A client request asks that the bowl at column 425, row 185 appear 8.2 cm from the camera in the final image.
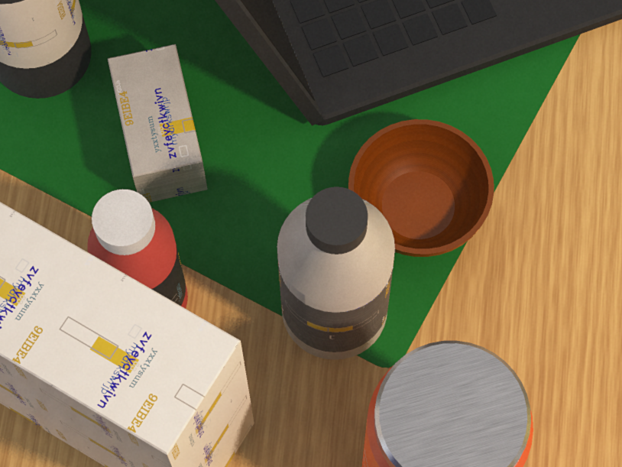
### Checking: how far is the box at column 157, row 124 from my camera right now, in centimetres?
~90 cm

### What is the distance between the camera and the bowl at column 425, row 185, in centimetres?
~92.7 cm

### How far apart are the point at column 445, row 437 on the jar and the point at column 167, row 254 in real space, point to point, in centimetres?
~17.8 cm

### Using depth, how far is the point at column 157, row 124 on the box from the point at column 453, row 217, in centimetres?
~17.6 cm

